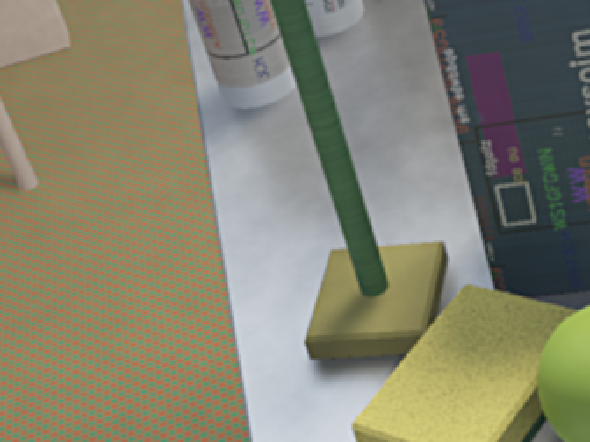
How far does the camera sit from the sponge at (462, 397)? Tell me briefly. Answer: 0.616m, roughly.
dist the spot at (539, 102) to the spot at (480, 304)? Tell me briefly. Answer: 0.097m
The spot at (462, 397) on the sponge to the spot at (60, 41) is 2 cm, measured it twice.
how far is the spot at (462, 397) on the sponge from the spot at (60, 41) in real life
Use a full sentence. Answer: Roughly 2.003m. The 2 cm figure must have the wrong number or unit.
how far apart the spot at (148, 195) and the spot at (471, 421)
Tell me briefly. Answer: roughly 1.531m
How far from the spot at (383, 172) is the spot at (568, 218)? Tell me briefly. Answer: That's roughly 0.166m.
